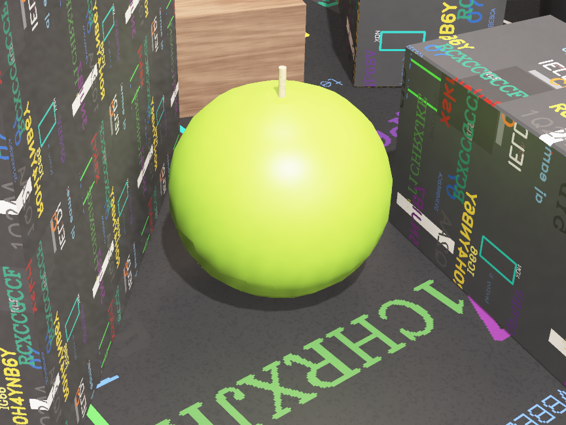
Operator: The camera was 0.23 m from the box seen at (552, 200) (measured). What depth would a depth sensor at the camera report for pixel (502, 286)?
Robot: Roughly 0.256 m.
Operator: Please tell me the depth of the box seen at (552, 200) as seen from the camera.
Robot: 0.23 m.
